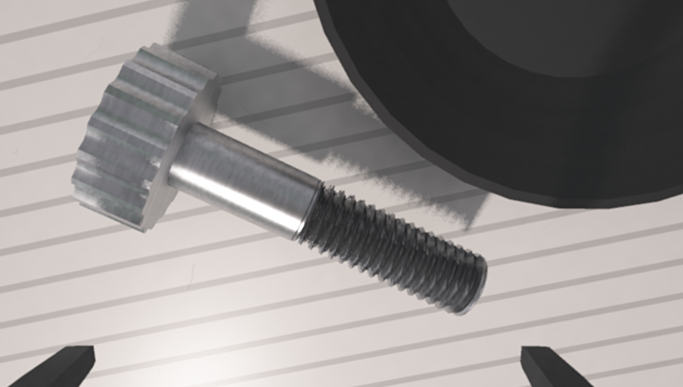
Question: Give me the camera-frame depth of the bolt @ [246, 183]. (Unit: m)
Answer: Roughly 0.138 m.

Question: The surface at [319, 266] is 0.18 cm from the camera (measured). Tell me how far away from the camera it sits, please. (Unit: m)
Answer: It looks closer to 0.18 m, so I'd double-check that 0.18 cm.

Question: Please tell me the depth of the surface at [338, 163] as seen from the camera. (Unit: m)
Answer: Roughly 0.171 m.

